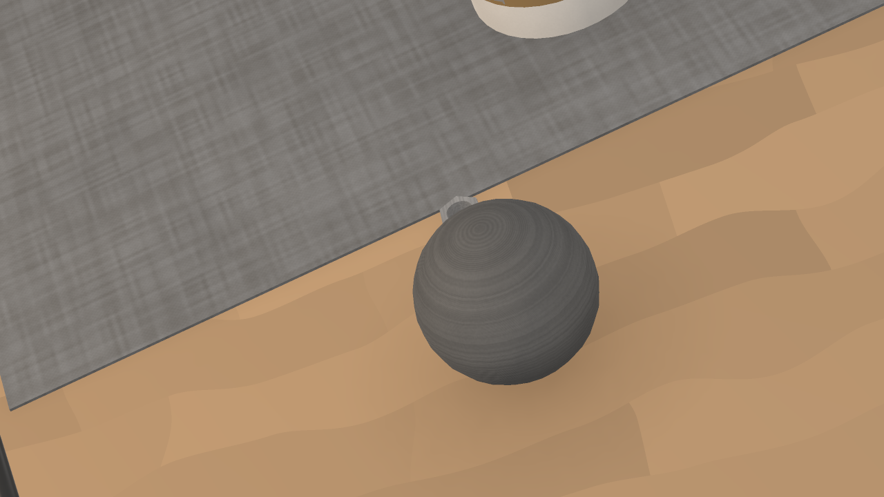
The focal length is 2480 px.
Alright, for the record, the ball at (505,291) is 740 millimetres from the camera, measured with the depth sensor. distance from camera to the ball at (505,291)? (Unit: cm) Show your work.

Depth: about 74.0 cm (as stated)
So the depth is 74.0 cm.
